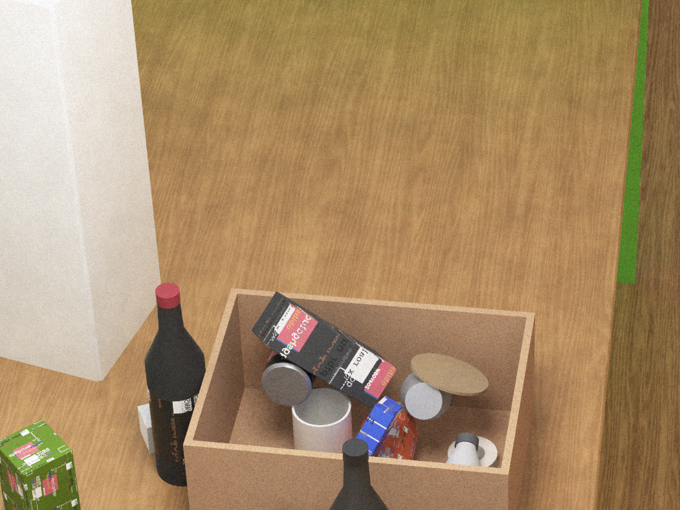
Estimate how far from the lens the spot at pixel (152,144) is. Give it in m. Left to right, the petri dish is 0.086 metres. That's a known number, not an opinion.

Roughly 3.88 metres.

